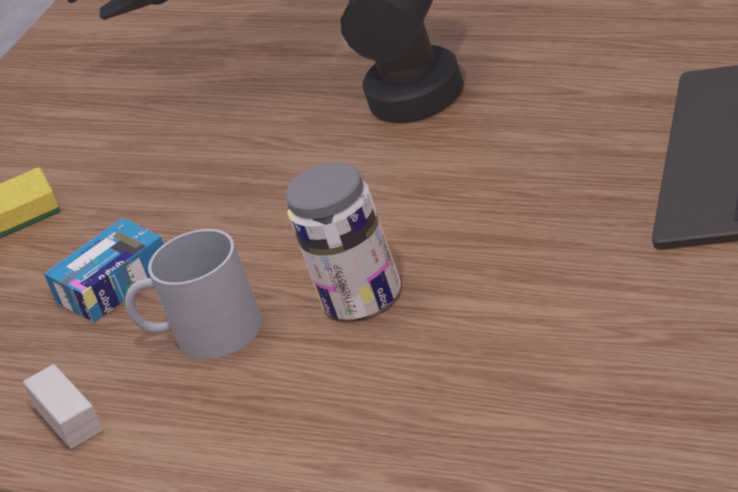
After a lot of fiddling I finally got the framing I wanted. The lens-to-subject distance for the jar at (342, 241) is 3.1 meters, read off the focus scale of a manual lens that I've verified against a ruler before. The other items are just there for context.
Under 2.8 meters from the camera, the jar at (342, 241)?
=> No.
